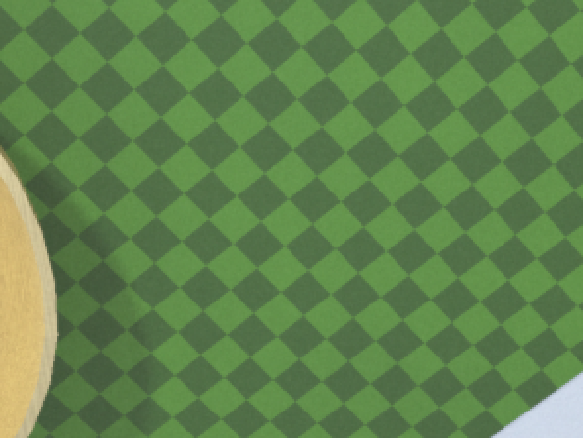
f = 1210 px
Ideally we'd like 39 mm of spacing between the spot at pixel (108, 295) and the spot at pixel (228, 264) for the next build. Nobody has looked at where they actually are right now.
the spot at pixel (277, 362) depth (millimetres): 359
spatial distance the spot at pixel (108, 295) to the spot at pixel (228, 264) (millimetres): 36
